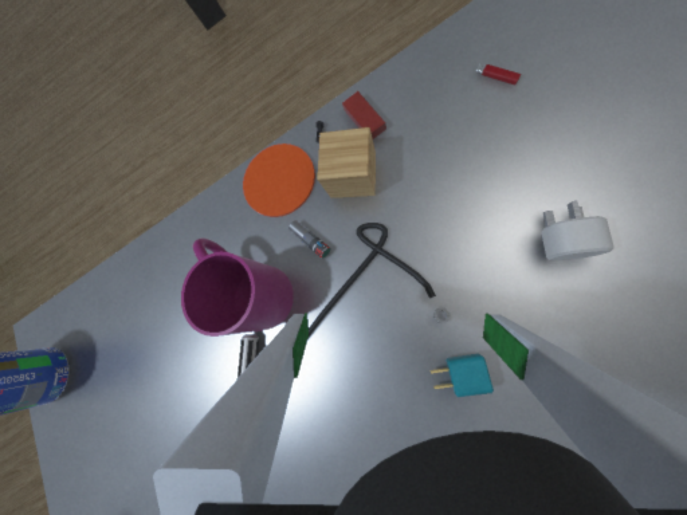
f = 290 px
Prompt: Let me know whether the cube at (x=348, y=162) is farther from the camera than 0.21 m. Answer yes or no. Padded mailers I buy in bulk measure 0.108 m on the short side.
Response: yes

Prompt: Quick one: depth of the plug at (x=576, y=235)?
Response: 0.222 m

